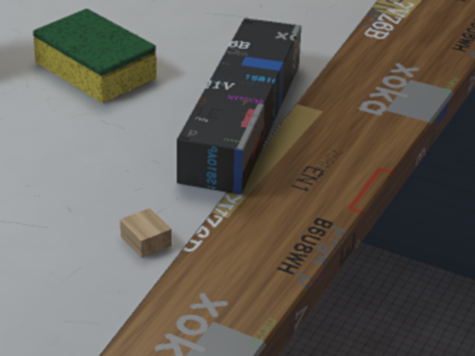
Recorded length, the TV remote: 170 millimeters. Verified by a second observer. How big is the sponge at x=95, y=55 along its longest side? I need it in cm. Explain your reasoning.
Depth ≈ 98.4 cm
Edge pixels: (41, 26), (145, 83)
Apparent span = √((145 - 41)² + (83 - 26)²) = 119 px
Focal length ≈ 1200 px
Actual span = depth · apparent span / focal length = 98.4 · 119 / 1200 = 9.8 cm
